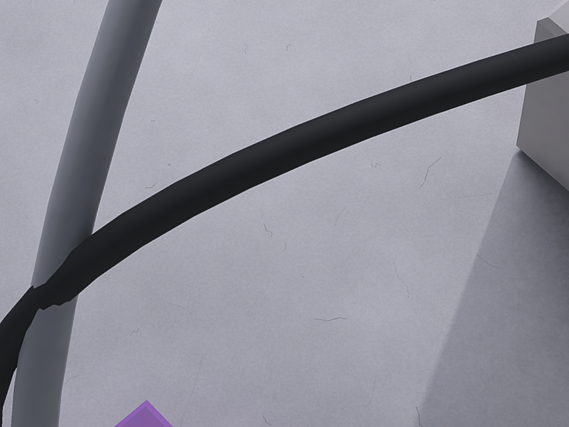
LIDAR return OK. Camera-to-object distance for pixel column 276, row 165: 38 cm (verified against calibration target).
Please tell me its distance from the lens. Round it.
38 cm
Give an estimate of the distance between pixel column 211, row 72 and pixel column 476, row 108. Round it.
approx. 8 cm
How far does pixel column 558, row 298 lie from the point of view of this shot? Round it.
approx. 56 cm
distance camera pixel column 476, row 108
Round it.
approx. 59 cm
